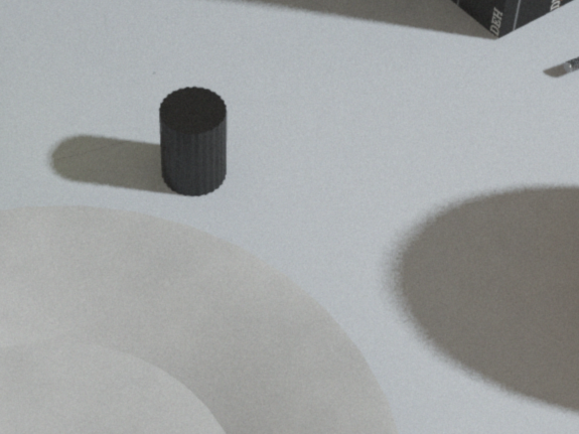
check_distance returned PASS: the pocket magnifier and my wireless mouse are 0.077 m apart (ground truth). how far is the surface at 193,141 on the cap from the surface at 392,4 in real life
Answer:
It's about 0.111 m.
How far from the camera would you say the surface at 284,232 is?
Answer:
Depth: 0.433 m.
